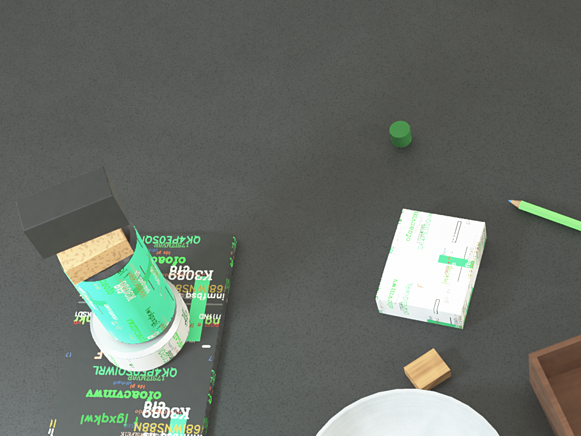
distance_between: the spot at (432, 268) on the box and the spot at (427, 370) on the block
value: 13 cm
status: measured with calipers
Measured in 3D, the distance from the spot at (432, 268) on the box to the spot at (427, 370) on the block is 13 cm.
